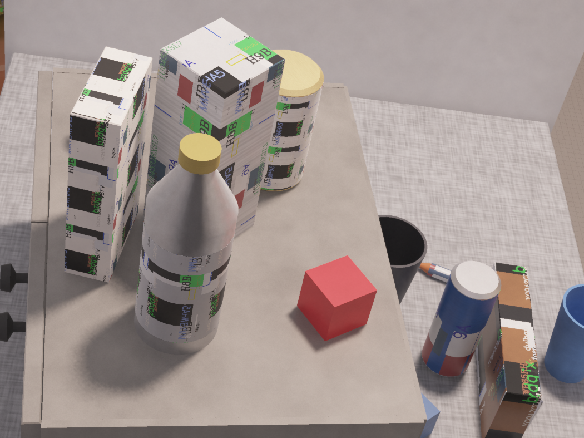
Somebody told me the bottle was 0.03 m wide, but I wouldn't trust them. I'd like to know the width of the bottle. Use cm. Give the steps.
Depth ~ 88.5 cm
Endpoints: (141, 238), (231, 248)
Size in the image = sqrt((231 - 141)**2 + (248 - 238)**2) = 91 px
Focal length ~ 1180 px
Physical size = depth * size in the image / focal length = 88.5 * 91 / 1180 = 6.8 cm
